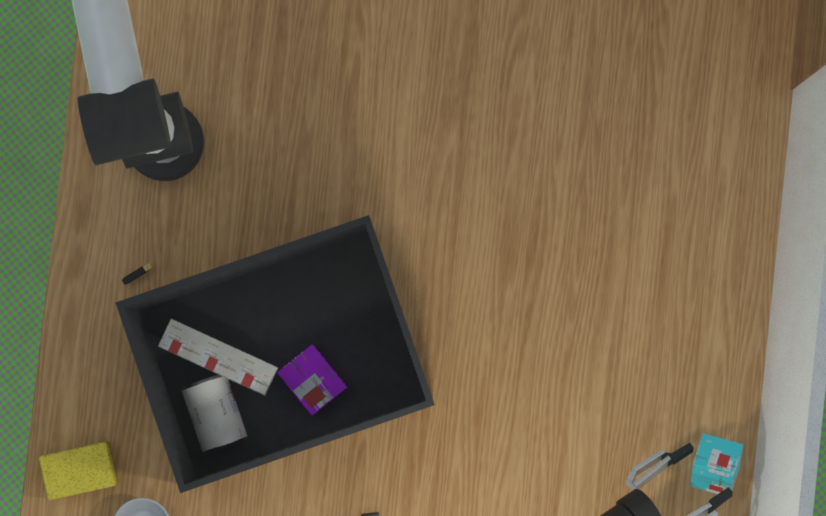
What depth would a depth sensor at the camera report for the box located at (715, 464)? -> 3.72 m
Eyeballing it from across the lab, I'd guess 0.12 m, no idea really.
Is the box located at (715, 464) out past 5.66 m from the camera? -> nope
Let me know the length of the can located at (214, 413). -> 0.11 m
